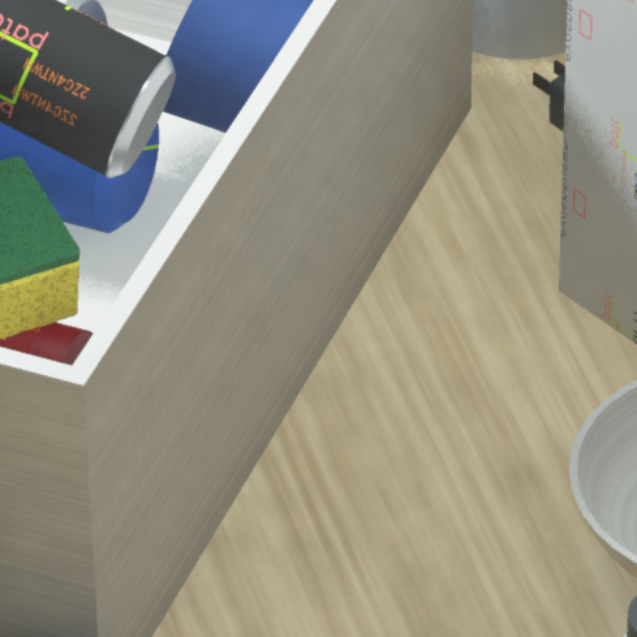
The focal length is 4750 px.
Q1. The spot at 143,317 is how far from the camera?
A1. 174 centimetres

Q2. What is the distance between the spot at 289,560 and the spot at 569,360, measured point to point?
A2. 16 centimetres

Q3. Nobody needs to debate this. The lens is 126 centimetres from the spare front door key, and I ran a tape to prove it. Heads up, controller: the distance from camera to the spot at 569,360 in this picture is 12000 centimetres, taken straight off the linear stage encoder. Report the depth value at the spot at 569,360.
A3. About 196 centimetres, going by the photo. Is 12000 centimetres a typo?

